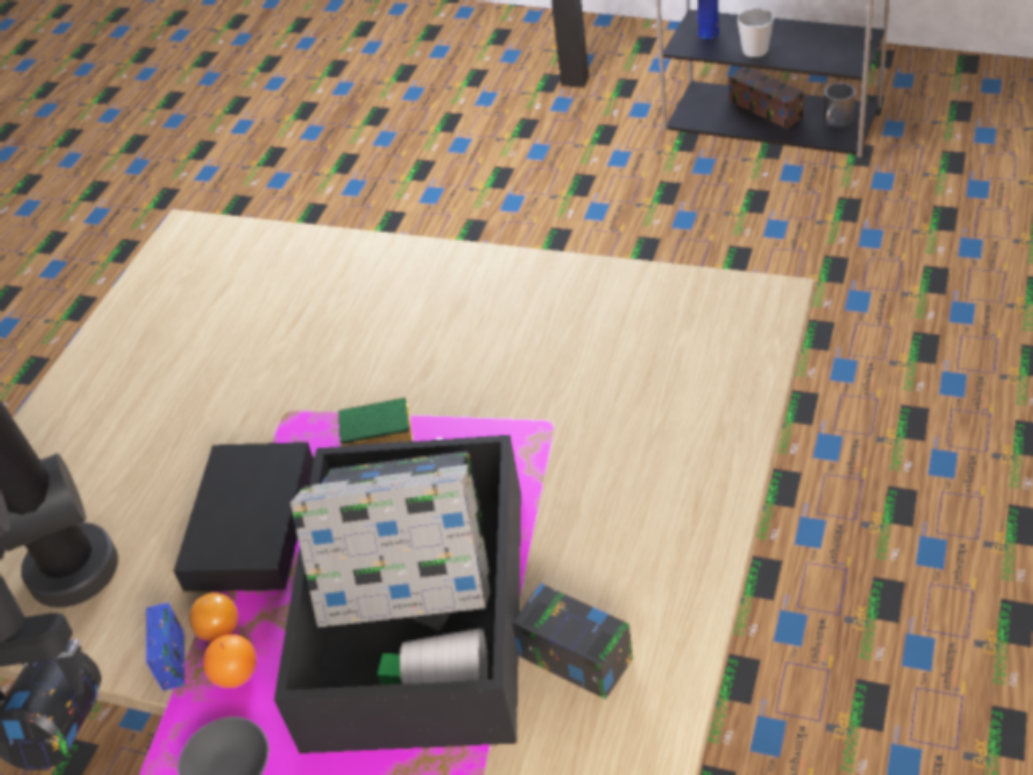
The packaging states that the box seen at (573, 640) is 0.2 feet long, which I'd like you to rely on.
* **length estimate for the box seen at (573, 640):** 0.2 feet
